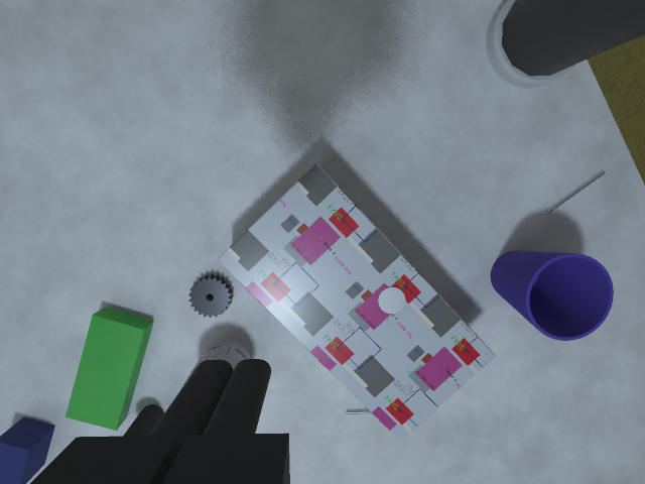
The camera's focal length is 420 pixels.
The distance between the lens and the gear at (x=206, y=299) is 16 inches.
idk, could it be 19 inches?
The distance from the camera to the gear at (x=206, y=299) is 16 inches.
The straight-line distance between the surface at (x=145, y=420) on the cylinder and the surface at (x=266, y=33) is 16 inches.
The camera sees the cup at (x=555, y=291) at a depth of 16 inches.
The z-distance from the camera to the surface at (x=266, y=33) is 16 inches.
